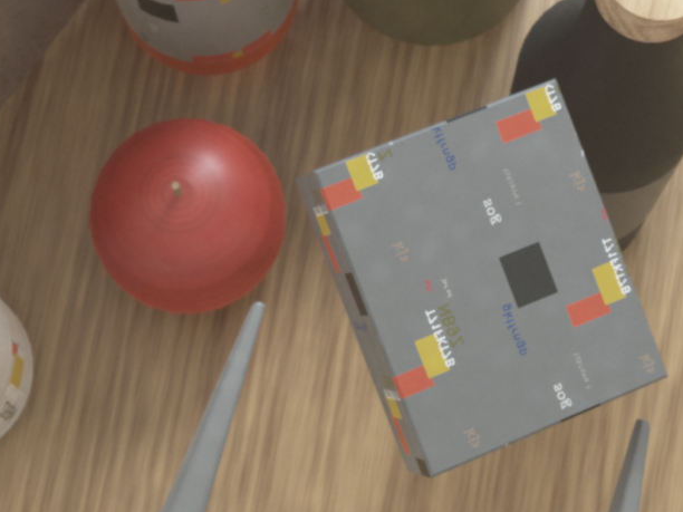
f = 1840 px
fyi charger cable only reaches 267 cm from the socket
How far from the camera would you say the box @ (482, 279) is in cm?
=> 46.2
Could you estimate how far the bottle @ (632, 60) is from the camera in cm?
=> 49.6
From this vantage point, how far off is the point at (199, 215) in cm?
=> 62.7
